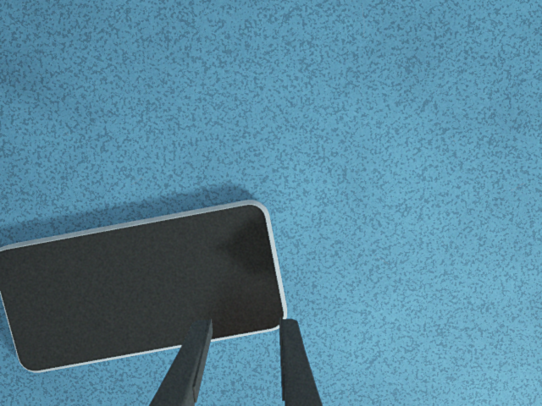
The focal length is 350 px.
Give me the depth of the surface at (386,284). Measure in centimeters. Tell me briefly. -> Its depth is about 19.6 cm.
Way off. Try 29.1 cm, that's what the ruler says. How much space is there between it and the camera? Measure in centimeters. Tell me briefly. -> That's 29.1 cm.
